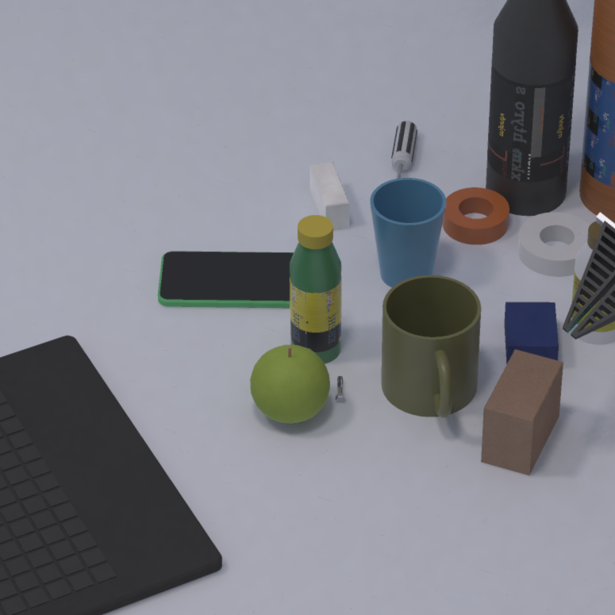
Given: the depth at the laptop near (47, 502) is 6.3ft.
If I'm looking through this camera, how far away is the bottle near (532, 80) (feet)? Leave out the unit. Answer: 6.9
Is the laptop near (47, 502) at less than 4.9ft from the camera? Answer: No
